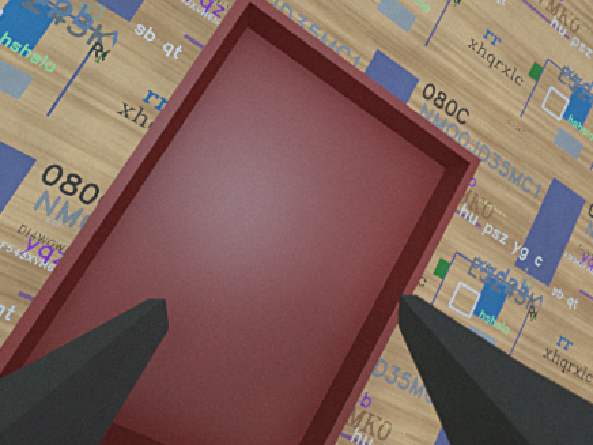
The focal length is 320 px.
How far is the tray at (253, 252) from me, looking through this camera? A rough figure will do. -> 0.22 m
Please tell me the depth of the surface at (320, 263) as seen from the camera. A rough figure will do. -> 0.23 m
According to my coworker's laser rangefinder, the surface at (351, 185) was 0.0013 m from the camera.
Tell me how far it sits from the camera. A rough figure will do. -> It looks closer to 0.23 m, so I'd double-check that 0.0013 m.
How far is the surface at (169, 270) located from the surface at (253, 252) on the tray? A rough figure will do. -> 0.05 m
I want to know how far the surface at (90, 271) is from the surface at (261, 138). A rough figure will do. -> 0.14 m
